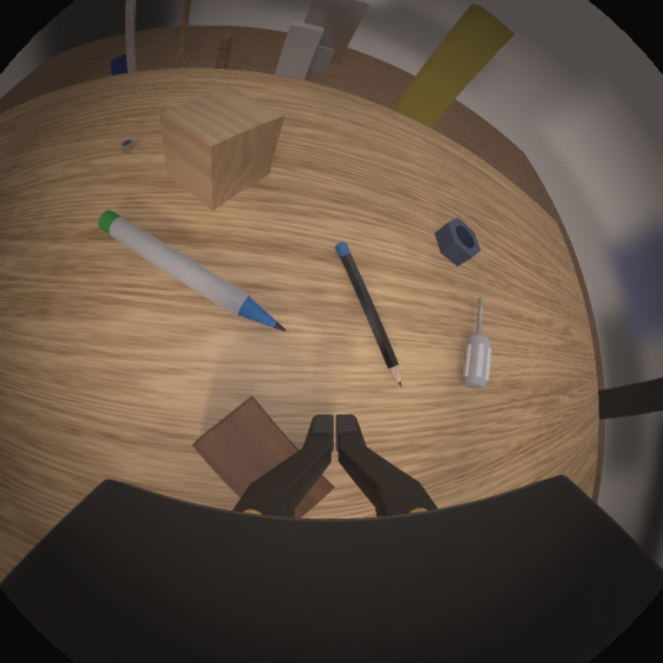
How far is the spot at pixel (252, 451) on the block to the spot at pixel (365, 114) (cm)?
37.2 cm
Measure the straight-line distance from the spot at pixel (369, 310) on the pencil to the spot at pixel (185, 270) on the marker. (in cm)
11.4 cm
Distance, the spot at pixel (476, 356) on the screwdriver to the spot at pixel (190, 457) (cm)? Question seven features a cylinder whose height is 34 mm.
20.3 cm
